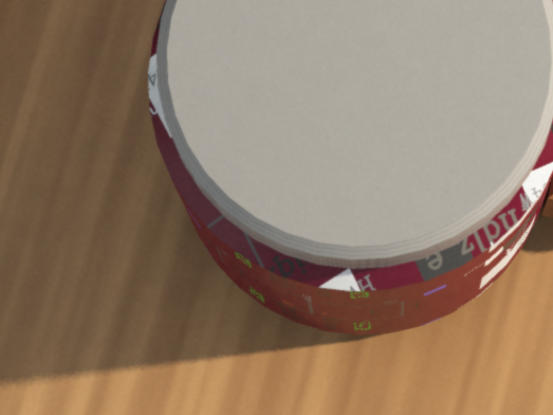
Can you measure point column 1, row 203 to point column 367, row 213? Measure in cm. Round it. 12 centimeters
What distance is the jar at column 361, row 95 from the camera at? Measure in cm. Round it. 45 centimeters
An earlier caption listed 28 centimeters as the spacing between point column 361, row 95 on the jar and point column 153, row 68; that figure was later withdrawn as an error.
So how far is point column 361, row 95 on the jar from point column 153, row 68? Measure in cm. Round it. 4 centimeters
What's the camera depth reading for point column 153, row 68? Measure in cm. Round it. 47 centimeters
